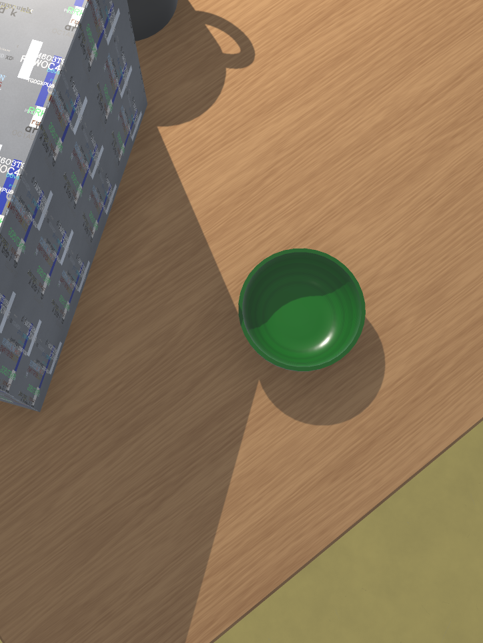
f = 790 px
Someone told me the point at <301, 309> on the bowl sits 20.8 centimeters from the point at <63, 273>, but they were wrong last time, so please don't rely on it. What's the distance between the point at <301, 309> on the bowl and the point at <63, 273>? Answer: Approximately 18 centimeters.
